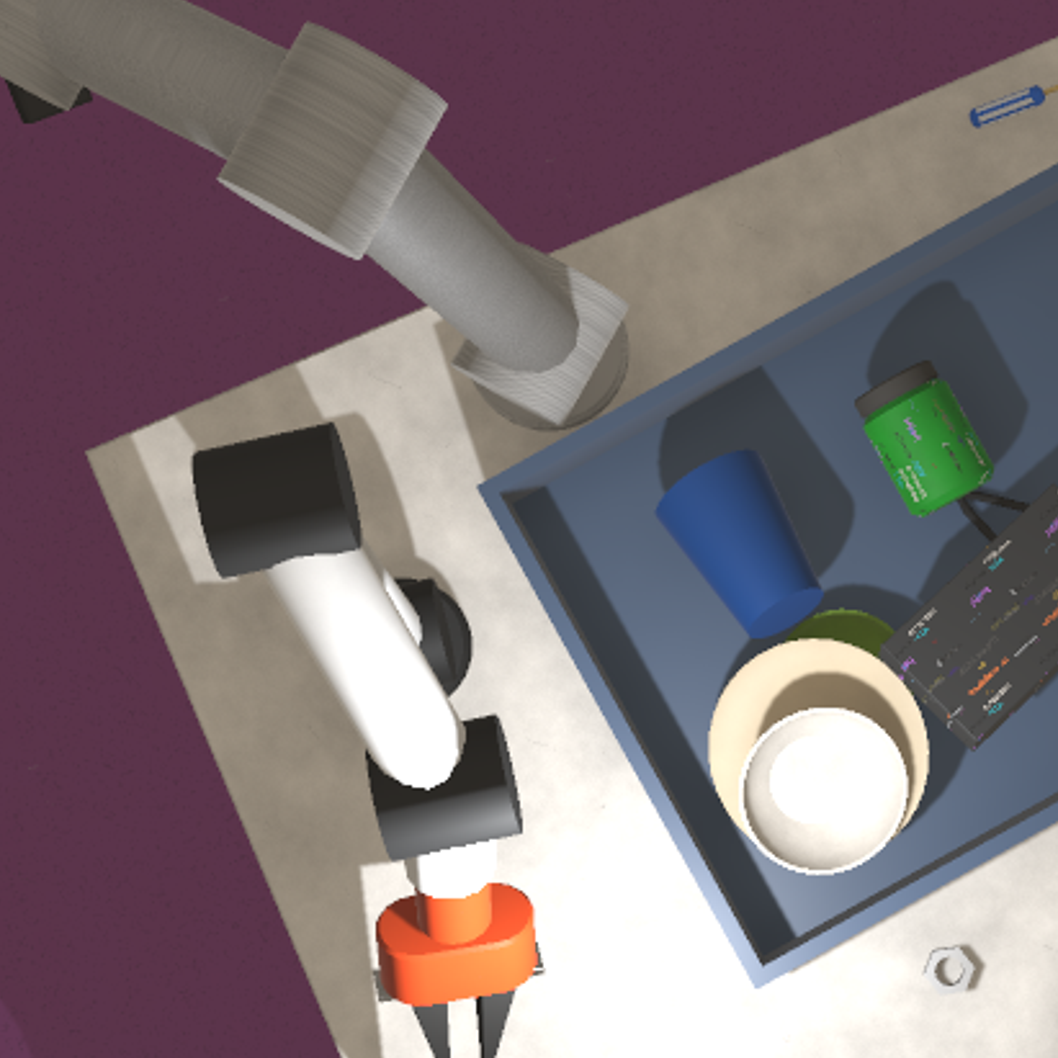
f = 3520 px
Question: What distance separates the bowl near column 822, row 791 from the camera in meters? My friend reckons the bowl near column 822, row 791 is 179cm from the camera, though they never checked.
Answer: 2.51

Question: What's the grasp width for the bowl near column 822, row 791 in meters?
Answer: 0.12

